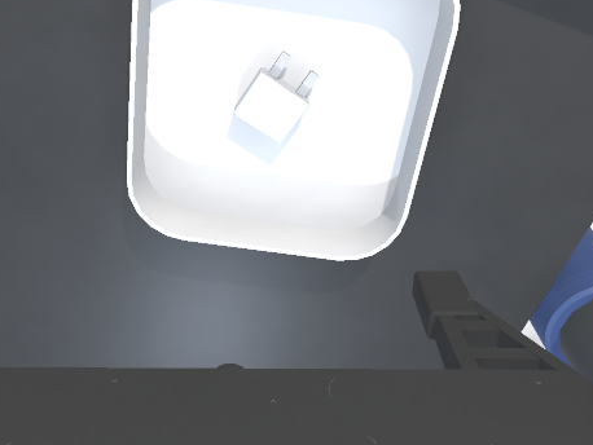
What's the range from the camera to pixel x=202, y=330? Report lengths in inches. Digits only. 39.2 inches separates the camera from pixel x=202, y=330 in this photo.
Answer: 39.2
